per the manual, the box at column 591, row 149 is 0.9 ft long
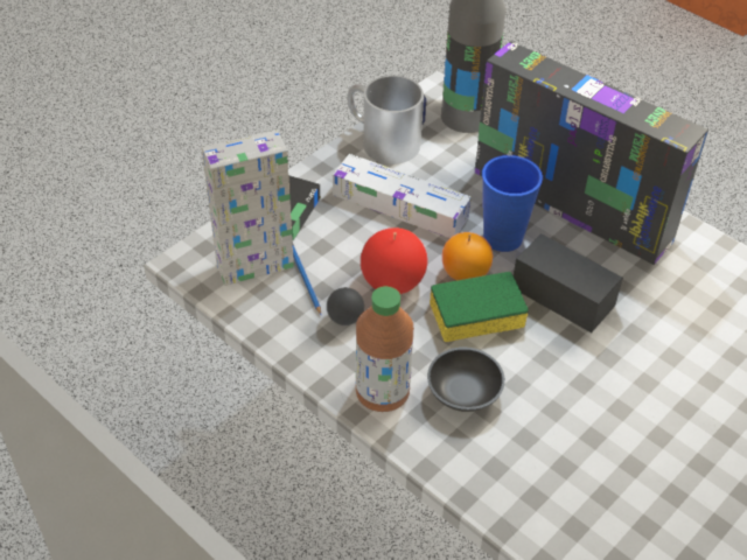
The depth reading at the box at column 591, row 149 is 4.3 ft.
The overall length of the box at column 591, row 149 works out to 0.9 ft.
